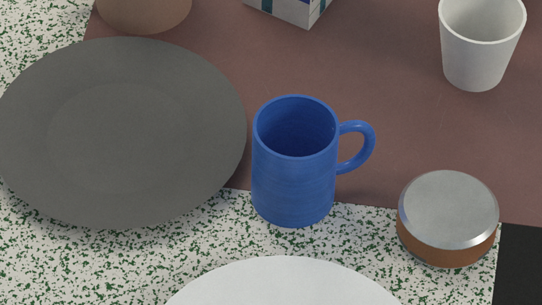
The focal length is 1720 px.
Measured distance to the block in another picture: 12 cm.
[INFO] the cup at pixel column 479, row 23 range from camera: 159 cm
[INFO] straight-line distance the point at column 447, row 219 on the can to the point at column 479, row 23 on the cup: 24 cm
